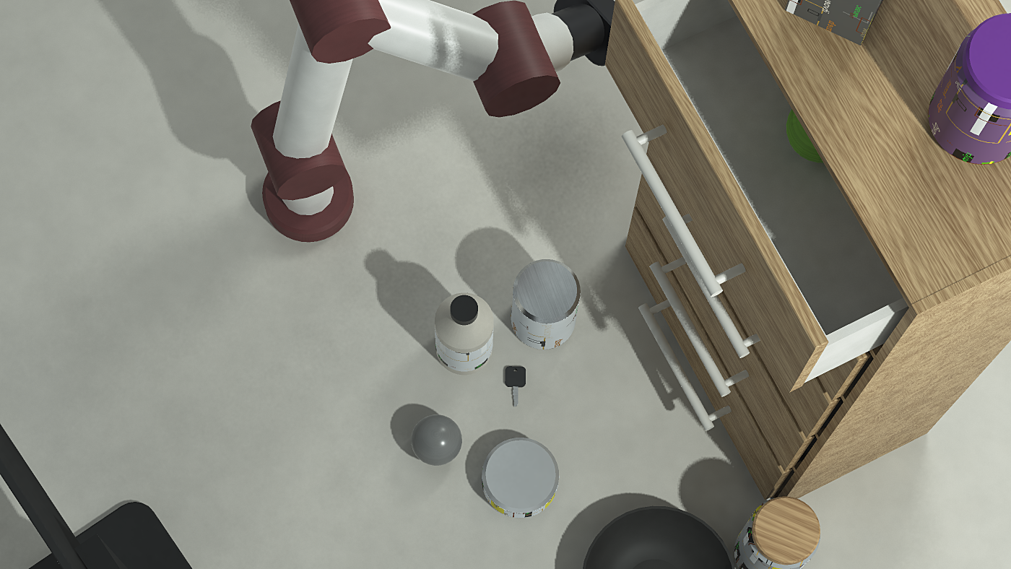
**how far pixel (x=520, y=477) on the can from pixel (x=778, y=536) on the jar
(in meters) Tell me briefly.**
Looks like 0.3 m.

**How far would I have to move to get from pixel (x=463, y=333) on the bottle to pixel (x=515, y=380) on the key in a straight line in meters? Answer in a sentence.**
I get 0.13 m.

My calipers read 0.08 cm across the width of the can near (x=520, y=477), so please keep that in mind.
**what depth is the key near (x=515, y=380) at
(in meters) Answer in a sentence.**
It's 2.29 m away.

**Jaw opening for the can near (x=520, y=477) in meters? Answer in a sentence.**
Roughly 0.08 m. The 0.08 cm figure must have the wrong number or unit.

